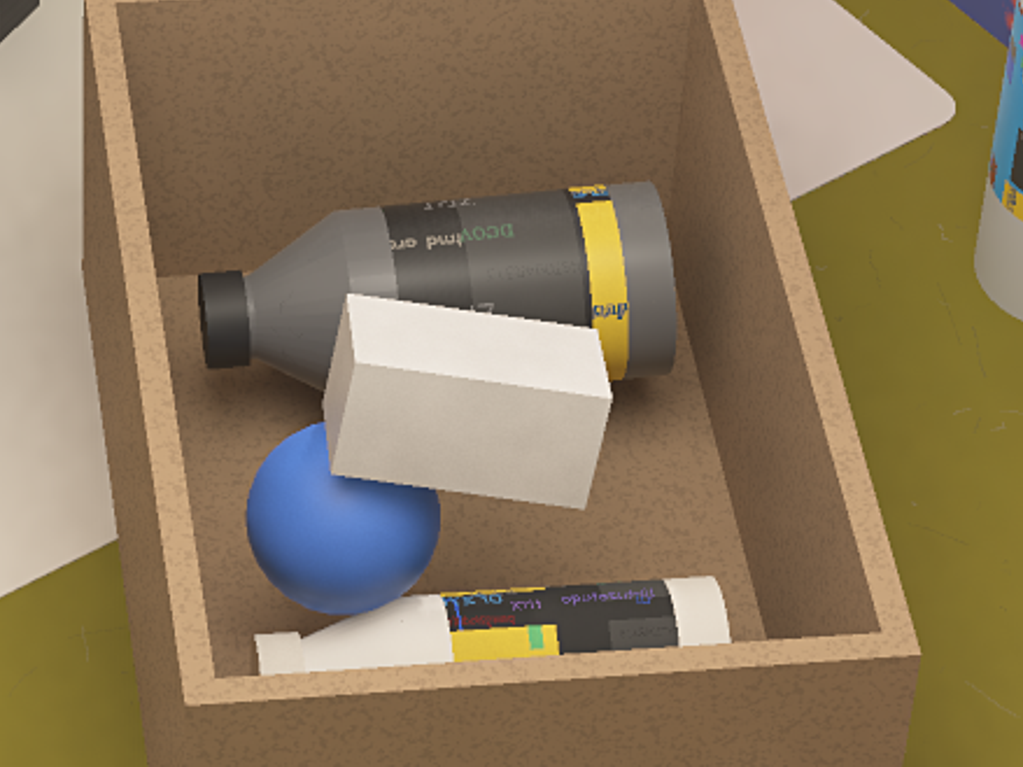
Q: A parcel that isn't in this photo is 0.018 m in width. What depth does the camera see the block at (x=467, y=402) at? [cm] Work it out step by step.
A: True size ≈ 8.0 cm
Endpoints: (328, 382), (605, 421)
Size in the image = sqrt((605 - 328)^2 + (421 - 382)^2) = 280 px
Focal length ≈ 5030 px
Distance = focal length * true size / size in the image = 5030 * 8.0 / 280 = 143.7 cm
